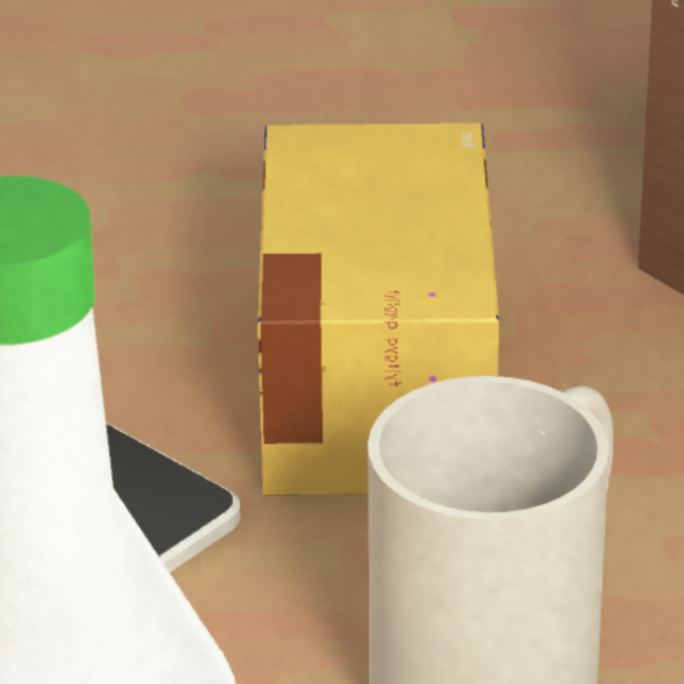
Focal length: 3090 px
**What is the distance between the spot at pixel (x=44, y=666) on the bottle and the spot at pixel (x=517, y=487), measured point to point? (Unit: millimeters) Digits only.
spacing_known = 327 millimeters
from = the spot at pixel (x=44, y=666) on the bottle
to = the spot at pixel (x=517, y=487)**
327

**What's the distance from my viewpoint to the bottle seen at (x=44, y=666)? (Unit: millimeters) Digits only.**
581

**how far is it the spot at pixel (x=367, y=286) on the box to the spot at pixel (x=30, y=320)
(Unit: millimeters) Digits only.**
414

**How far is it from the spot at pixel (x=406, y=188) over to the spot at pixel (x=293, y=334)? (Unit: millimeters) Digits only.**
84

